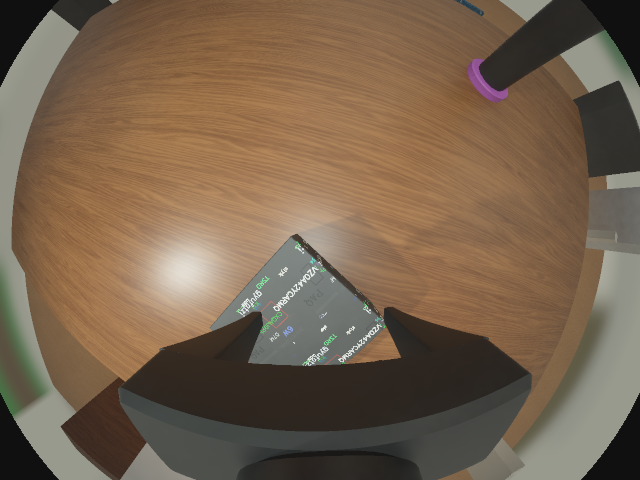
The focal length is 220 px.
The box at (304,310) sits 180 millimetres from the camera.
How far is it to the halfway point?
That comes to 90 millimetres.

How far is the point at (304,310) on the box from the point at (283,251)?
53 millimetres

